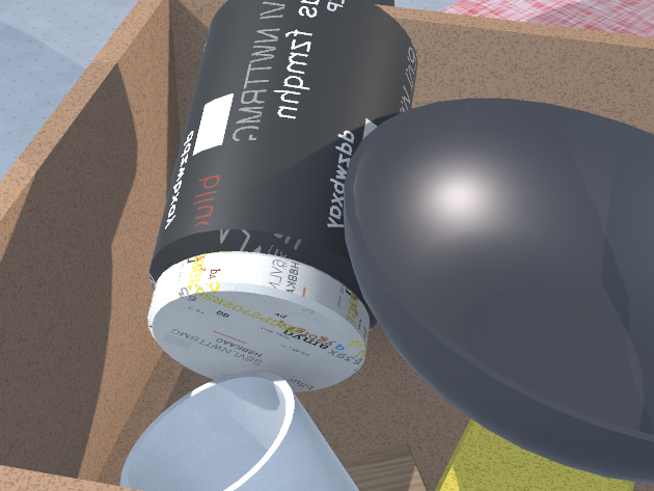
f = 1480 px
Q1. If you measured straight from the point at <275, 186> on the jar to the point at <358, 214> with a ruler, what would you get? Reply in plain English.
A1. 29 millimetres

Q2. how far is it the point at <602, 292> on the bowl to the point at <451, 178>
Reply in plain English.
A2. Around 70 millimetres.

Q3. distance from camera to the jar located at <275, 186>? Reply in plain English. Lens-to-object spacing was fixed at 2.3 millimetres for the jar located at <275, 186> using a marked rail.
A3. About 488 millimetres, going by the photo. Is 2.3 millimetres a typo?

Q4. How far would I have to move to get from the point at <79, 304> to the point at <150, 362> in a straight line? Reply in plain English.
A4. It's about 106 millimetres.

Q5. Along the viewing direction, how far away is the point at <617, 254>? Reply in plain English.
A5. It's 548 millimetres away.

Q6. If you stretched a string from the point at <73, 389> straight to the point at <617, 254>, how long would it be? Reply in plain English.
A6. That's roughly 221 millimetres.

